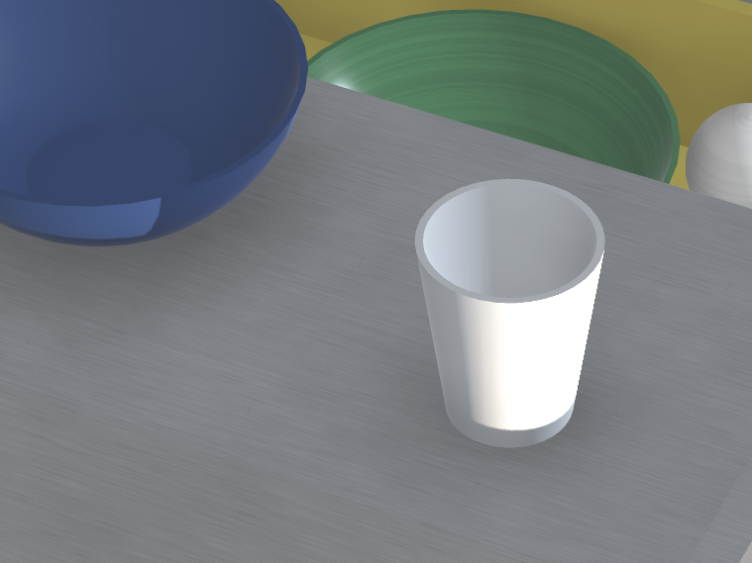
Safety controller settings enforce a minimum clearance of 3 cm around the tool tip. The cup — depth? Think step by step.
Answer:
True size ≈ 9.9 cm
Edges: (498, 179), (547, 439)
Size in pixels = √((547 - 498)² + (439 - 179)²) = 265 px
Focal length ≈ 3870 px
Depth = focal length · true size / size in pixels = 3870 · 9.9 / 265 = 144.6 cm
